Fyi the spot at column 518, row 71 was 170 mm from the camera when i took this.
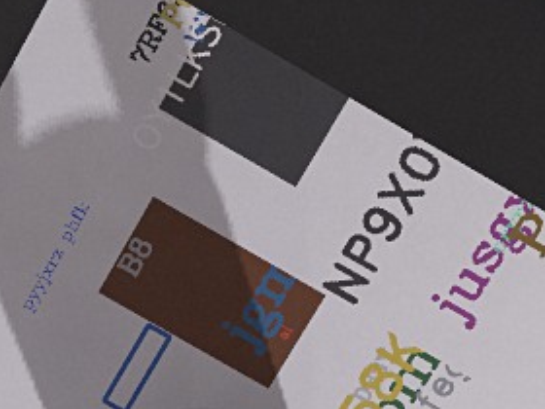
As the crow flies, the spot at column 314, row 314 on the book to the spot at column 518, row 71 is 67 mm.
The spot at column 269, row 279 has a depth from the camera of 141 mm.
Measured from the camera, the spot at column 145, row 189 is 136 mm away.
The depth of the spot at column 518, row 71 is 170 mm.
